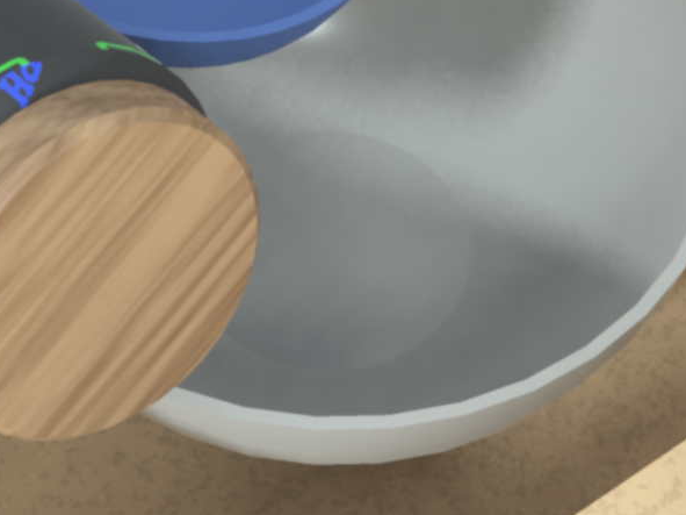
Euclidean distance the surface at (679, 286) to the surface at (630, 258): 40mm
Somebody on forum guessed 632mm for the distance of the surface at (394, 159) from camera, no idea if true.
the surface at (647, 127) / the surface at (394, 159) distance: 69mm
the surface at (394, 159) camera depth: 585mm
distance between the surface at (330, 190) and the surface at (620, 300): 89mm
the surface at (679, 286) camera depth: 572mm
